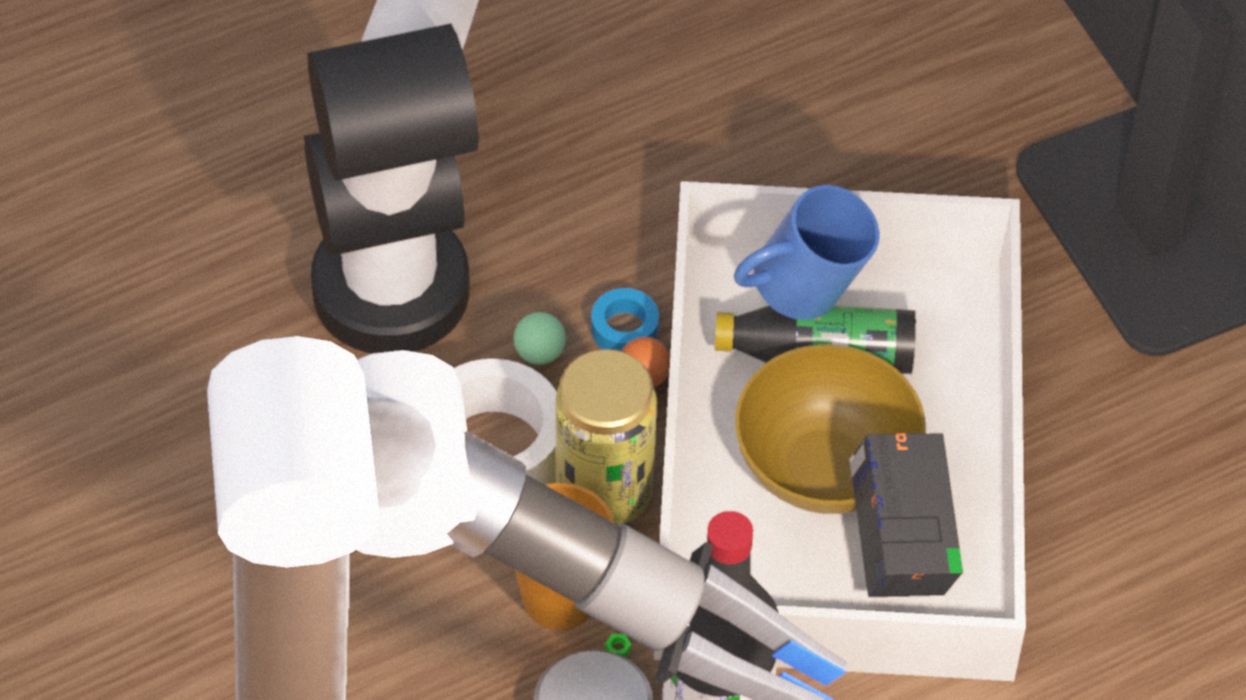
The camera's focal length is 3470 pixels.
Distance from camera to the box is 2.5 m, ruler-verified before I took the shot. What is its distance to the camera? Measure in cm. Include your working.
Depth = 250.0 cm (your figure)
Answer: 250.0 cm
